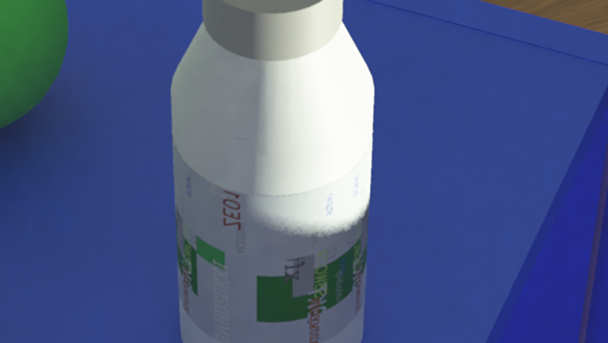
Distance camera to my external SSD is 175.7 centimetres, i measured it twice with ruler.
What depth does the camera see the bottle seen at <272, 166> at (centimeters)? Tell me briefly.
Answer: 47.8cm.
